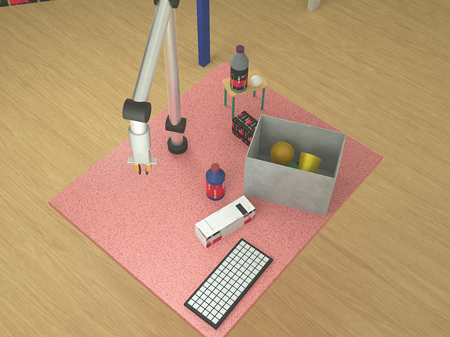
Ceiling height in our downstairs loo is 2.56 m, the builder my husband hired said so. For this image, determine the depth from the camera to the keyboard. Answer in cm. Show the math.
Actual size ≈ 29.9 cm
Edges: (199, 317), (256, 247)
Size in pixels = √((256 - 199)² + (317 - 247)²) = 90 px
Focal length ≈ 570 px
Distance = focal length · actual size / size in pixels = 570 · 29.9 / 90 = 189.4 cm
